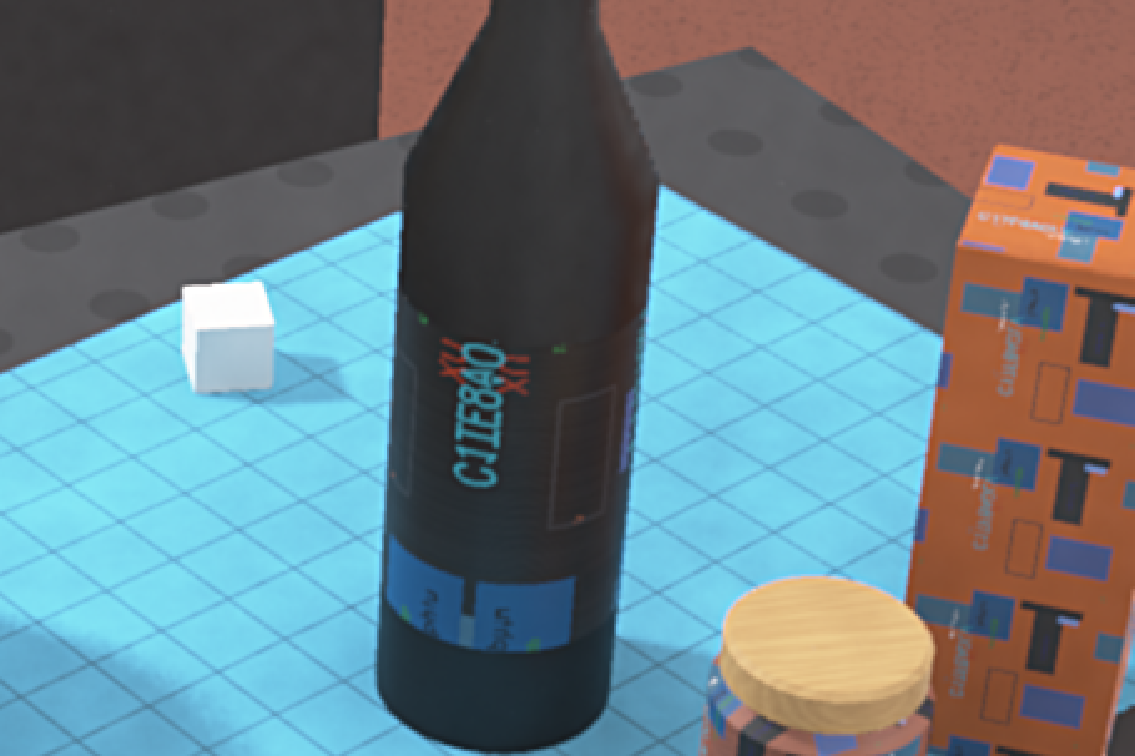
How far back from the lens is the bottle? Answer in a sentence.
The camera is separated from the bottle by 108 centimetres.
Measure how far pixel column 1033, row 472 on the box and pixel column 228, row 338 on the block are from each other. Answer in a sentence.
Taking depth into account, pixel column 1033, row 472 on the box and pixel column 228, row 338 on the block are 33 centimetres apart.
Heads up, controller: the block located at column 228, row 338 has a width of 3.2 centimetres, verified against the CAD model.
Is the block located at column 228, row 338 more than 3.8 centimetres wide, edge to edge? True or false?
false
